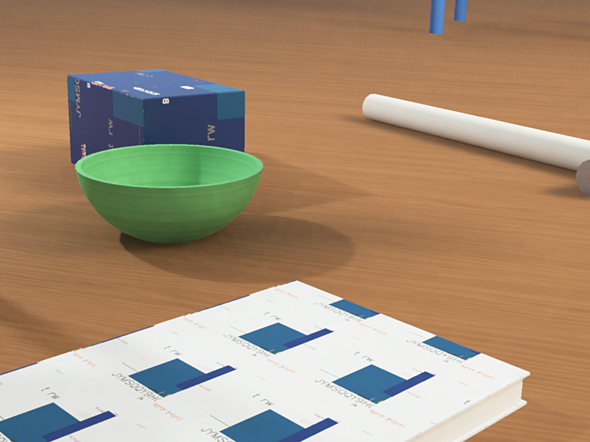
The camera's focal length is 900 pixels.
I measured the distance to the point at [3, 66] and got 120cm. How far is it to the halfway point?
60cm.
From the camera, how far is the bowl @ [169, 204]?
48cm.
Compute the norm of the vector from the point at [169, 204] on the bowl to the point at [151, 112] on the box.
13cm.
